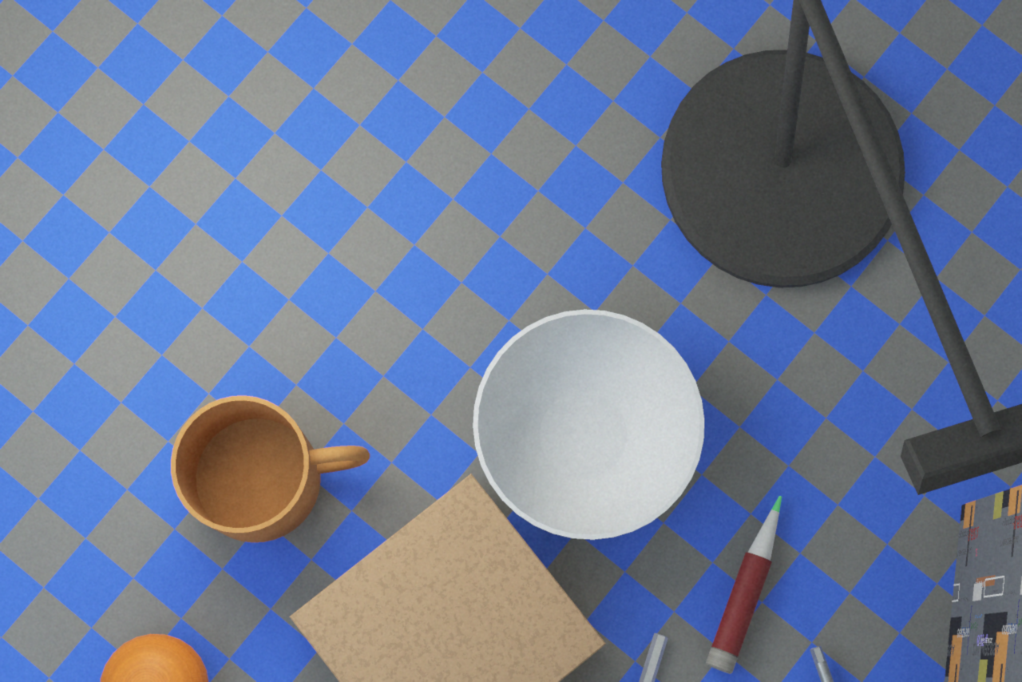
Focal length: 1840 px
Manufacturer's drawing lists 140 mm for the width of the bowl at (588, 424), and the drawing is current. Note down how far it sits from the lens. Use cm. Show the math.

Physical size = 14.0 cm (your figure)
Edges: (473, 424), (703, 424)
Apparent size = 703 - 473 = 230 px
Depth = focal length · physical size / apparent size = 1840 · 14.0 / 230 = 112.0 cm
